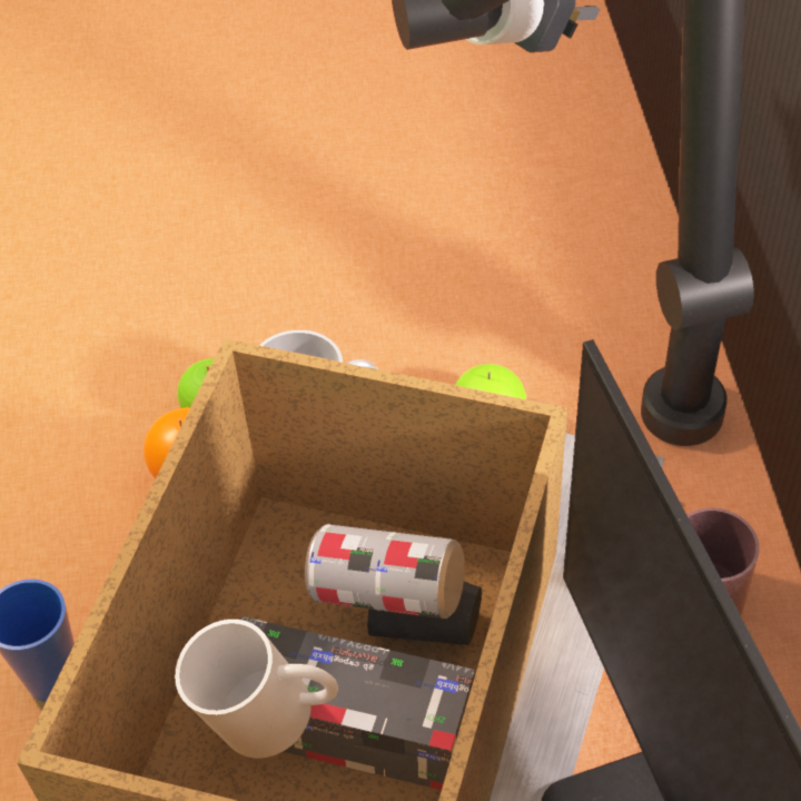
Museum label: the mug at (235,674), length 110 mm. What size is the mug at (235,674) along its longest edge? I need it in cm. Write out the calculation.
Actual span ~ 11.0 cm (as stated)
So the length is 11.0 cm.
